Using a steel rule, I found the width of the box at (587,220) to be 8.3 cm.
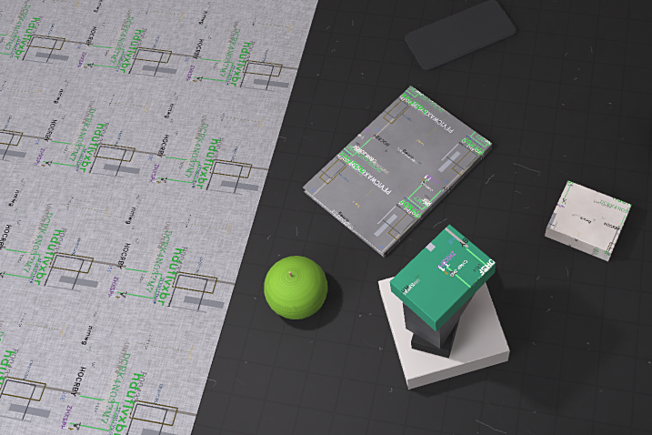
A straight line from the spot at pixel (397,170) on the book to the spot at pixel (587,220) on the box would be 25 cm long.
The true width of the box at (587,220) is 8.3 cm.
